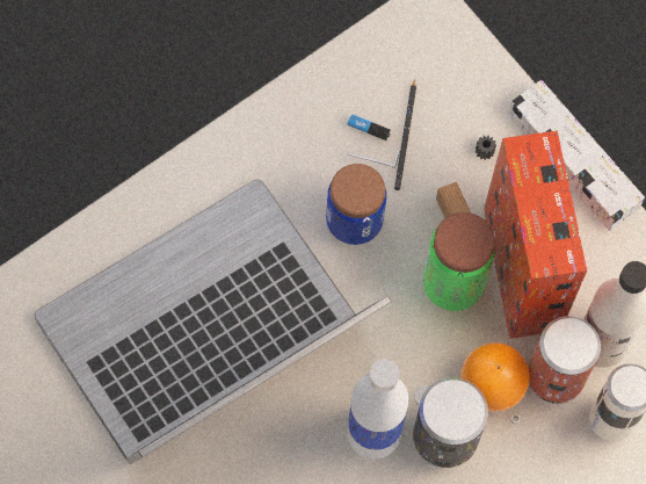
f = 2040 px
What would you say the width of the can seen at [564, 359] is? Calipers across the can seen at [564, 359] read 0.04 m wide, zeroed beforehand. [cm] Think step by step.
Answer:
True size ≈ 4.0 cm (as stated)
So the width is 4.0 cm.
